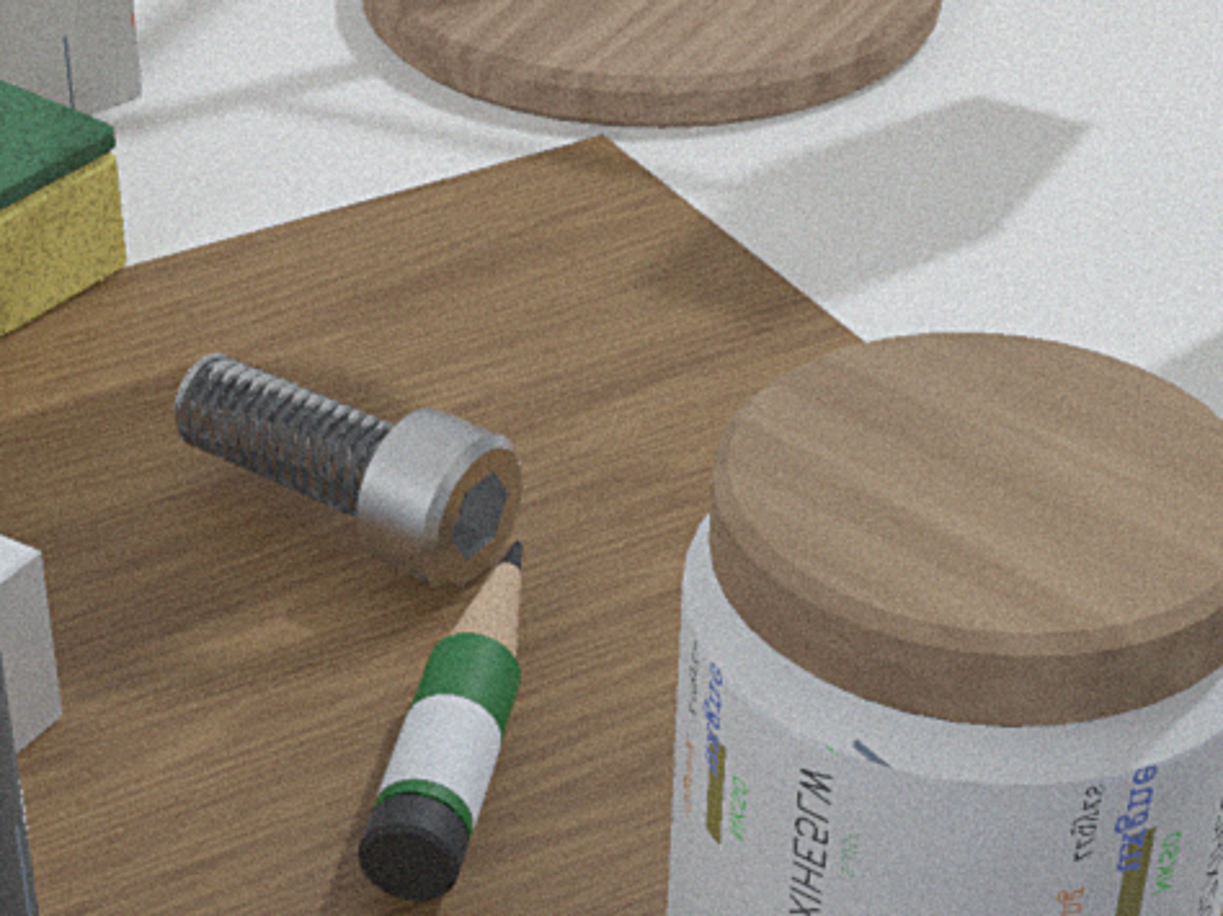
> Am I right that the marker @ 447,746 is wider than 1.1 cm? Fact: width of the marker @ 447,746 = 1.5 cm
yes
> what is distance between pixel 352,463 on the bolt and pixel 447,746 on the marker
I get 7.4 cm.
